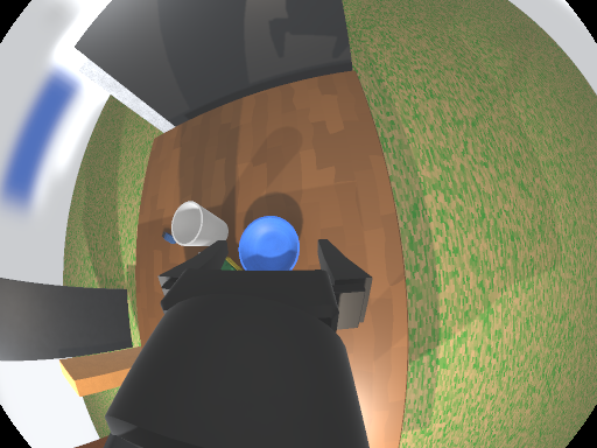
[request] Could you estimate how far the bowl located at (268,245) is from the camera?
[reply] 13 in
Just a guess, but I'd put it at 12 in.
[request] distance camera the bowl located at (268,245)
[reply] 13 in
